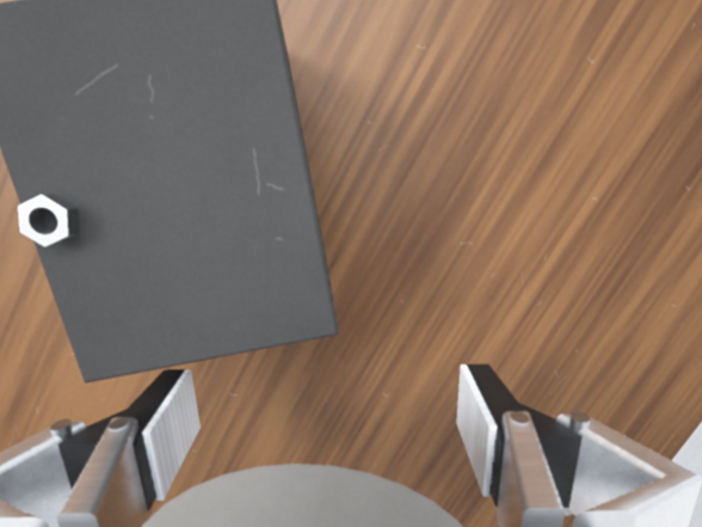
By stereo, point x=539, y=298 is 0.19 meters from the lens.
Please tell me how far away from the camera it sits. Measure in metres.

0.19

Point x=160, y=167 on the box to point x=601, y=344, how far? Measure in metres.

0.201

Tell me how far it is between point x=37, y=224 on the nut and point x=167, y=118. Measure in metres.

0.038

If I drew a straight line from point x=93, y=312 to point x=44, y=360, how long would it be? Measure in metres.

0.104

